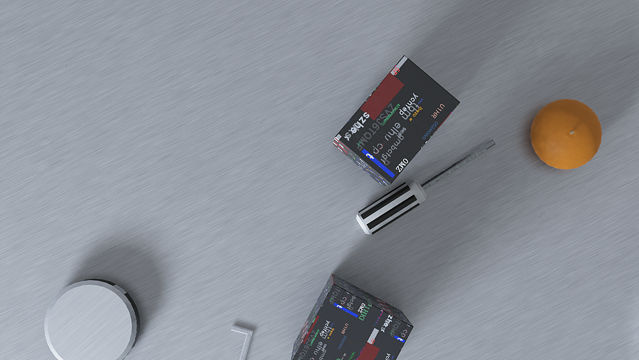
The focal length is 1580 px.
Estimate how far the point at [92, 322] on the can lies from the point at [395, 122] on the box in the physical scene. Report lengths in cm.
approximately 35 cm

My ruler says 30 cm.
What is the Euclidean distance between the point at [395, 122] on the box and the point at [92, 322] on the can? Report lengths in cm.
30 cm

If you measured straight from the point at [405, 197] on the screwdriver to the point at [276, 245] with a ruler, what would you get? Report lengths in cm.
approximately 11 cm

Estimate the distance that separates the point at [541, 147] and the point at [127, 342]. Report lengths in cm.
approximately 36 cm

